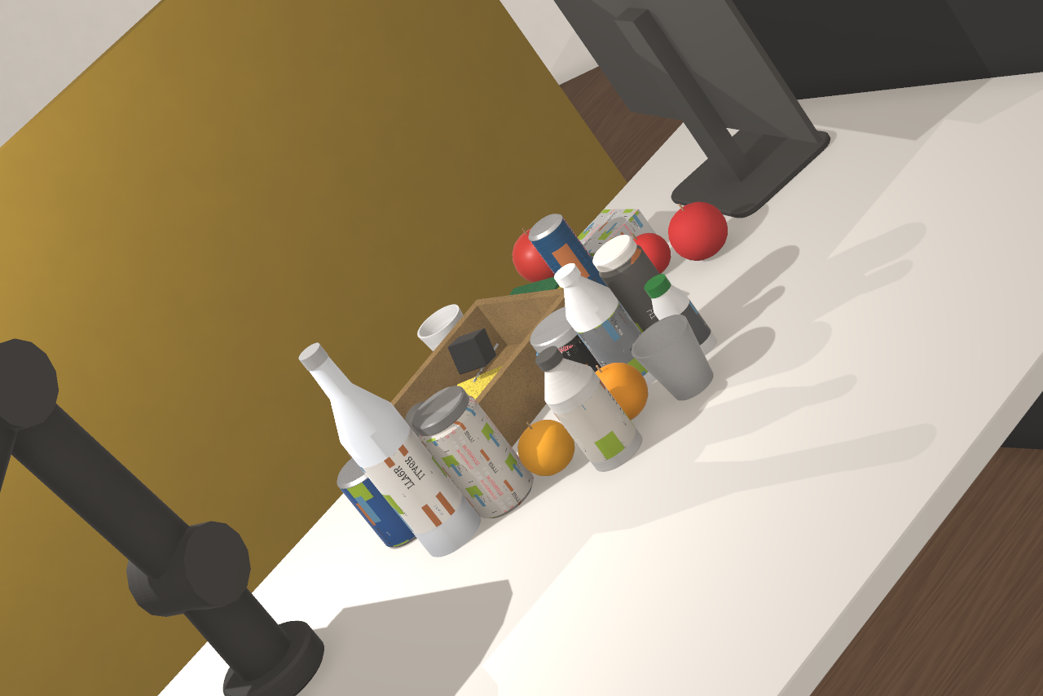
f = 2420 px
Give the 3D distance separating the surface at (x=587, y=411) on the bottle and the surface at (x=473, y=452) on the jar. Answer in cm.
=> 16 cm
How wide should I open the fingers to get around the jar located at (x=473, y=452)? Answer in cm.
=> 8 cm
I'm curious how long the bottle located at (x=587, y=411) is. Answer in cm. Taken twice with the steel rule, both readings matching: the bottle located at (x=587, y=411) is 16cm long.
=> 16 cm
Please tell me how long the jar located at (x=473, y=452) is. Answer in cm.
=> 16 cm
